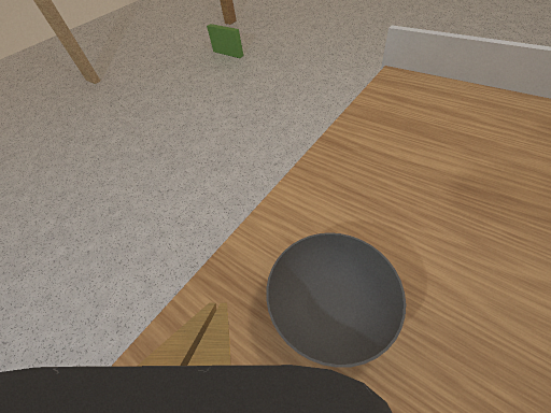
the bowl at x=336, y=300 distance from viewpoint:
43.2 centimeters.
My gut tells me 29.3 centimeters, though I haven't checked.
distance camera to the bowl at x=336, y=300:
43.2 centimeters.
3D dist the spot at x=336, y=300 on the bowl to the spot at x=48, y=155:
230 centimeters.
